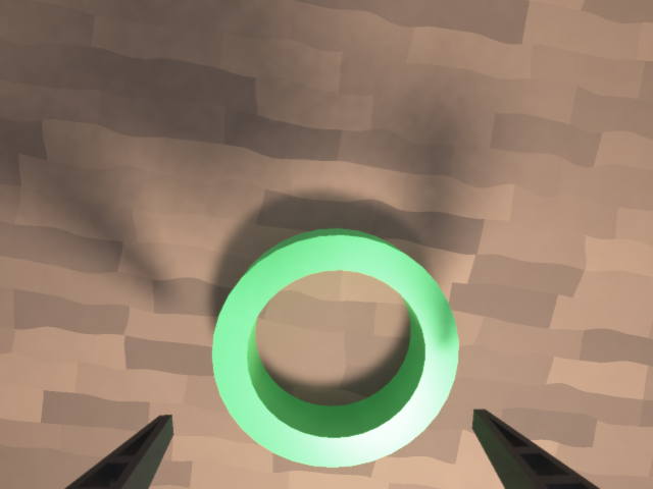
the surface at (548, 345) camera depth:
19 cm
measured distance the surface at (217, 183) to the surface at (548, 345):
18 cm
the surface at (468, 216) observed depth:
17 cm
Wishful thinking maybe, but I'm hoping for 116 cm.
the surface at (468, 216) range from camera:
17 cm
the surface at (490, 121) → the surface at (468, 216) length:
4 cm
